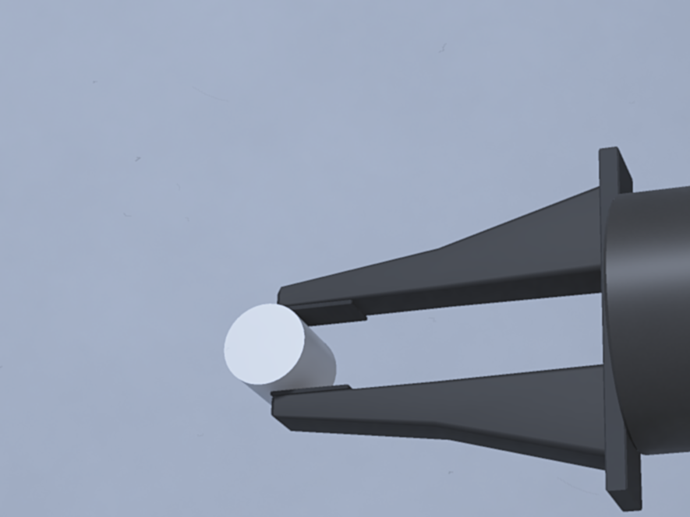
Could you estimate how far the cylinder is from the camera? 49.4 cm.
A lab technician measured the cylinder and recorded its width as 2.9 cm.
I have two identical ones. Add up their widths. 5.8 cm.
